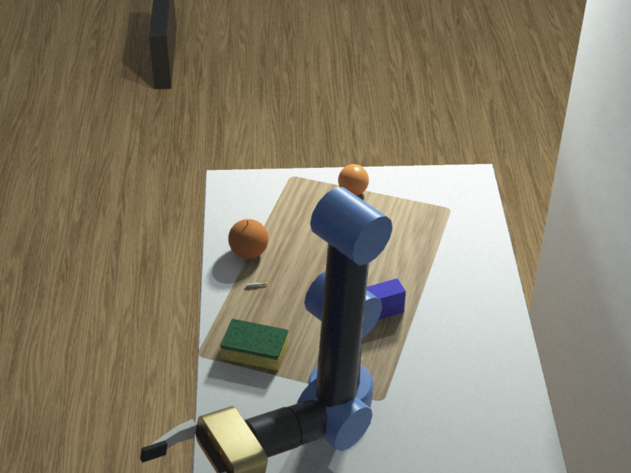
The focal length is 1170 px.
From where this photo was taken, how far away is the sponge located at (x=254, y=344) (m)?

That's 1.81 metres.

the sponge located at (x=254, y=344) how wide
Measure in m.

0.07 metres or so.

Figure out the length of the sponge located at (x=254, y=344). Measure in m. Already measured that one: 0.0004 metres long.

About 0.1 metres, going by the photo. Is 0.0004 metres a typo?

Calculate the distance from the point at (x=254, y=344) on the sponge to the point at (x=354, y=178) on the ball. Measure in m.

I get 0.42 metres.

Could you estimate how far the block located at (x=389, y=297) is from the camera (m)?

Maybe 1.87 metres.

